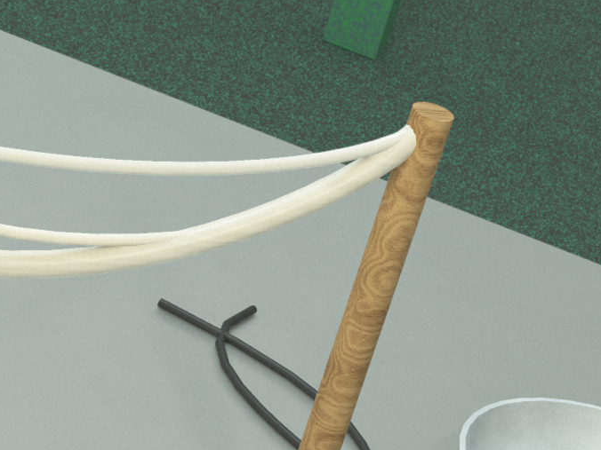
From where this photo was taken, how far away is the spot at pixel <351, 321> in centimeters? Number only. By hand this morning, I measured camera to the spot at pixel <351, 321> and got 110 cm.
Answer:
110
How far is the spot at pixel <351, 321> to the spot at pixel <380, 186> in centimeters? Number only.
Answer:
53.5
